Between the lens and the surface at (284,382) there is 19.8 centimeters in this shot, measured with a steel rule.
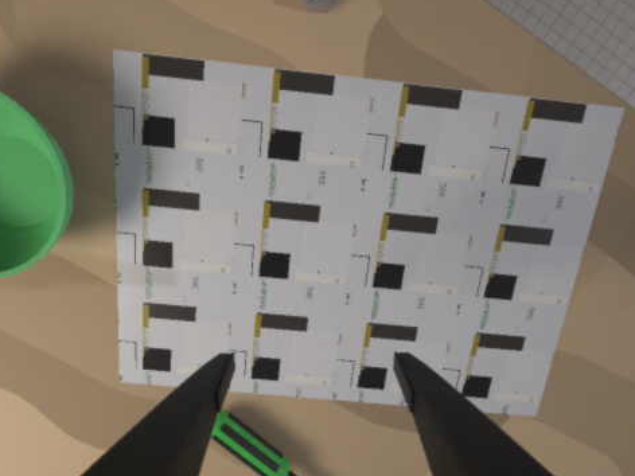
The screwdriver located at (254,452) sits 18.9 centimeters from the camera.
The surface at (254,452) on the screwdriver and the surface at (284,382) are 4.1 centimeters apart.
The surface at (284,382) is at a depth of 19.8 centimeters.
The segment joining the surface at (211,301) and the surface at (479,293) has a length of 14.9 centimeters.
